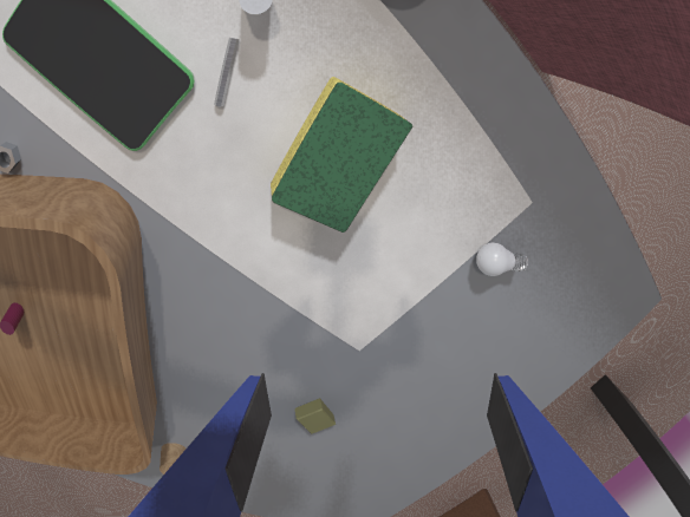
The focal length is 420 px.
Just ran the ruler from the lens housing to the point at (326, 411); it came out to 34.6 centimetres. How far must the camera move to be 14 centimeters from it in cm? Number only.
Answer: 20.6
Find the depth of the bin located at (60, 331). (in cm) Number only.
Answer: 26.1
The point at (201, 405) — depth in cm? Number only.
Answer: 32.8
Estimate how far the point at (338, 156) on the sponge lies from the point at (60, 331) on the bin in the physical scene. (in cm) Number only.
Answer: 23.6
